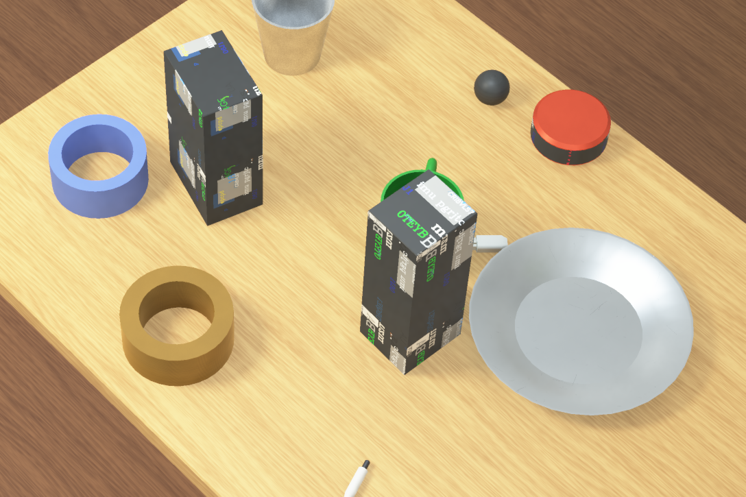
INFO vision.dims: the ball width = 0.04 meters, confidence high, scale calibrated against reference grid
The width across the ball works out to 0.04 meters.
